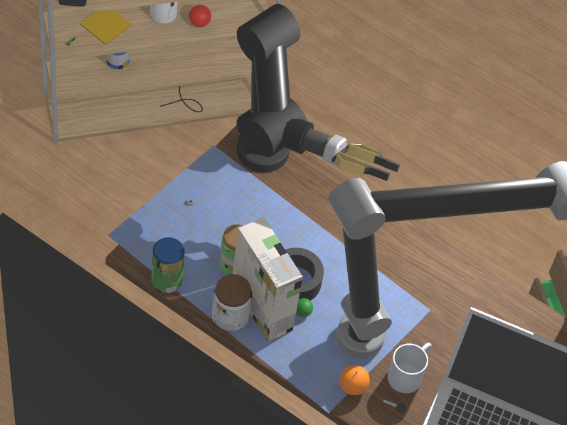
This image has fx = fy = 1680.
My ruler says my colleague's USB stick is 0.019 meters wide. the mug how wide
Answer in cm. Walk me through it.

Distance ≈ 348.8 cm
Edges: (392, 361), (425, 370)
Apparent size = √((425 − 392)² + (370 − 361)²) = 34 px
True size = distance × apparent size ÷ focal length = 348.8 × 34 ÷ 1680 = 7.1 cm
